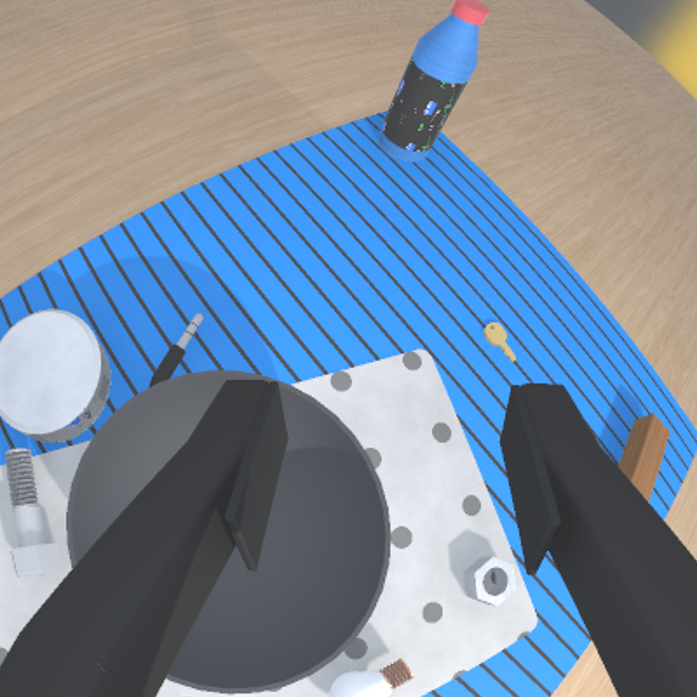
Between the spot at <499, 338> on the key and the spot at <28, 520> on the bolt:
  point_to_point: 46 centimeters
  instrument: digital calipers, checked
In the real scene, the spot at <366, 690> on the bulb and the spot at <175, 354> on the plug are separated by 30 centimeters, point to point.
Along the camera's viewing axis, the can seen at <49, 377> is 30 centimeters out.
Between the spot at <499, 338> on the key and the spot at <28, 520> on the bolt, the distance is 46 centimeters.
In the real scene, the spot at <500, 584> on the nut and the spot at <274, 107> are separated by 174 centimeters, point to point.
